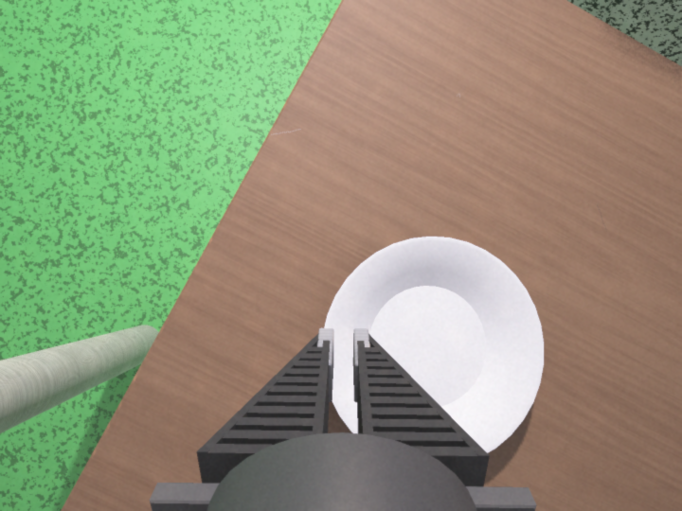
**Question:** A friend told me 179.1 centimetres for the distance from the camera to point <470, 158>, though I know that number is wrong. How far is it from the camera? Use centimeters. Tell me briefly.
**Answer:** Seen from the camera, point <470, 158> lies at a depth of 30.8 centimetres.

